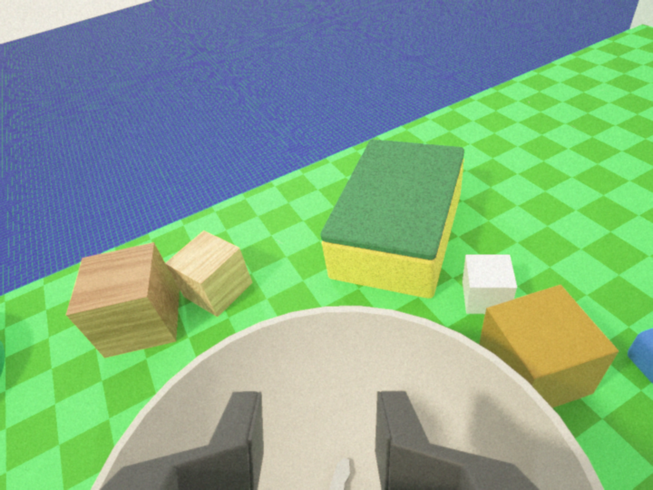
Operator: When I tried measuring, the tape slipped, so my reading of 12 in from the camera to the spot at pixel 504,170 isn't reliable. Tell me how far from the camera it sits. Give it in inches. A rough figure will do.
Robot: The spot at pixel 504,170 is at a depth of 14 in.
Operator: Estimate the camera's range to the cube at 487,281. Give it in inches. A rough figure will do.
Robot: Relative to the camera, the cube at 487,281 sits at a depth of 10 in.
